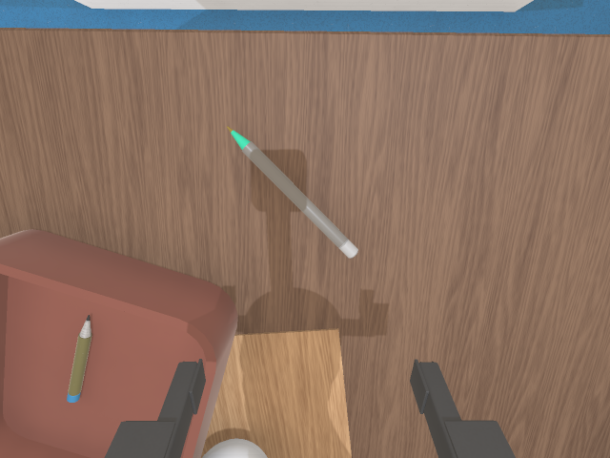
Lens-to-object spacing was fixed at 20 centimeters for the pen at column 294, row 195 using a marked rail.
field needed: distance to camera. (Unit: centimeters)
20 centimeters
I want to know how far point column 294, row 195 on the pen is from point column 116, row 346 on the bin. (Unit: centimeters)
About 16.5 centimeters
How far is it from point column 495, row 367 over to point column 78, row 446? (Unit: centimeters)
About 31.1 centimeters
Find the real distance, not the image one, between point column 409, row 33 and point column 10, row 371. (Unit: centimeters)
About 34.4 centimeters
